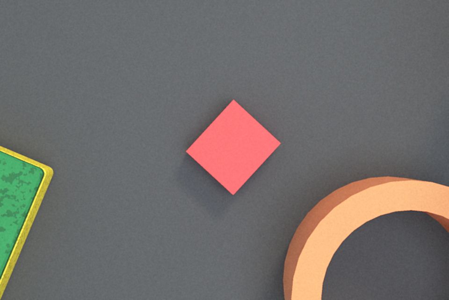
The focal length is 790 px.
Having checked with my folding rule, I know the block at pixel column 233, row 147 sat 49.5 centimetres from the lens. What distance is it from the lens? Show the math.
Depth ~ 49.5 cm (as stated)
No estimate is needed, so the answer is 49.5 cm.
